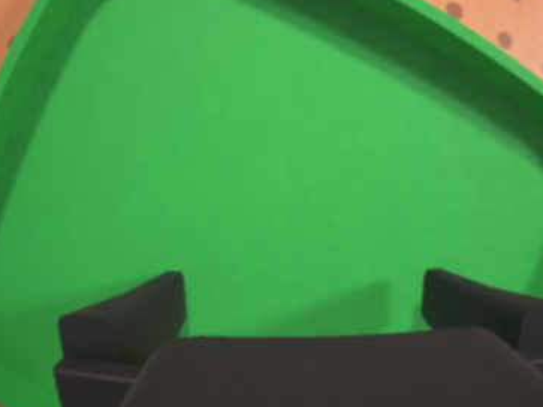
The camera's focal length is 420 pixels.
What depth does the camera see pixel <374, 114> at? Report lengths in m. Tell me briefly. 0.138 metres from the camera.
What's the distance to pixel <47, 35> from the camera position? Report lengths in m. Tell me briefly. It's 0.122 metres away.
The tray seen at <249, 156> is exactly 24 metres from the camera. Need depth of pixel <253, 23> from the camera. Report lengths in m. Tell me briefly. 0.133 metres or so.
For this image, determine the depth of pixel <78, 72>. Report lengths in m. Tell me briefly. Somewhere near 0.13 metres.
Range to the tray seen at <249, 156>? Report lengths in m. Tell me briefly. It looks closer to 0.136 metres, so I'd double-check that 24 metres.
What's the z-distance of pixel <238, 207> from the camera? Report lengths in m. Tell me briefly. Depth: 0.137 metres.
